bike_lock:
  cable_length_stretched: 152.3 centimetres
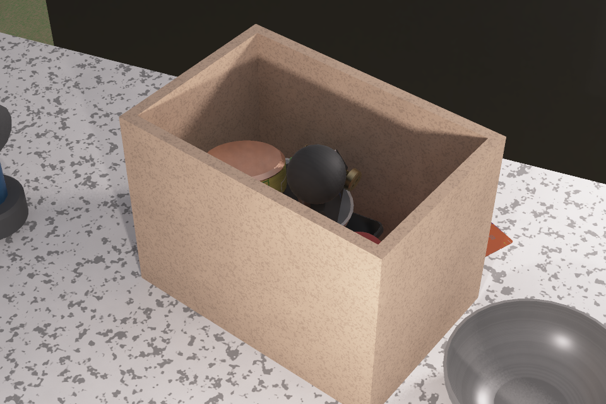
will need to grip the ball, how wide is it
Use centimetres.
About 5.6 cm
